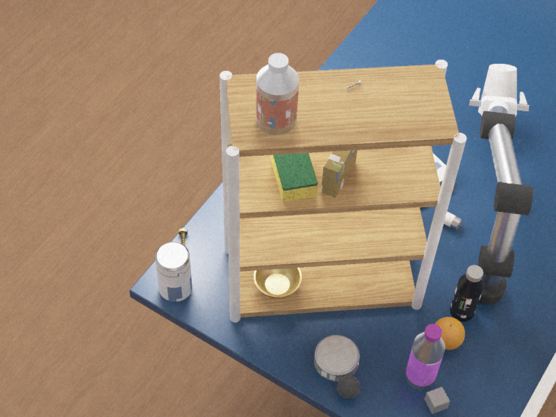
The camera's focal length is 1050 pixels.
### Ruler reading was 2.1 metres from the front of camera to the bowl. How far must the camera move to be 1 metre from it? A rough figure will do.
1.1 metres.

